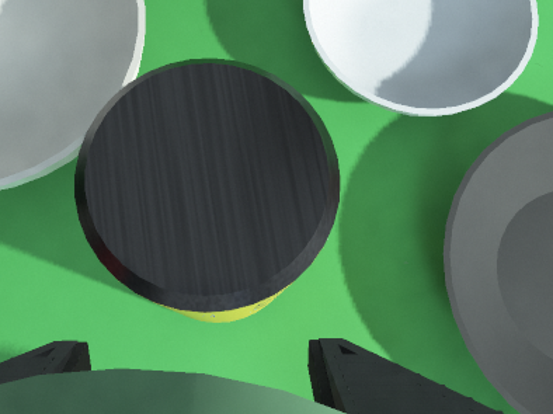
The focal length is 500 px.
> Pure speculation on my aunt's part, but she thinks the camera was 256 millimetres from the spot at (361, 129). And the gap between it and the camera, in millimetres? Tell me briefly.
The camera sees the spot at (361, 129) at a depth of 262 millimetres.
